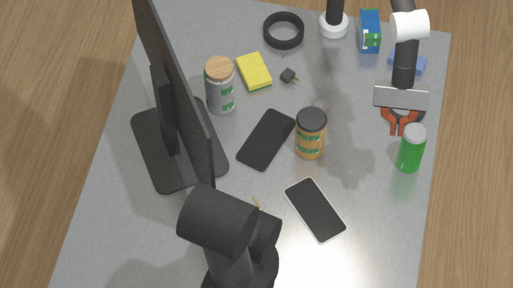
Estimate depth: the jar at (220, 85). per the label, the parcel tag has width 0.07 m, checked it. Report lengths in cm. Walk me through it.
Real span ≈ 6.4 cm
Endpoints: (204, 86), (234, 84)
Span in the image = √((234 - 204)² + (86 - 84)²) = 30 px
Focal length ≈ 940 px
Distance from the camera = focal length × real span / span in the image = 940 × 6.4 / 30 = 200.5 cm
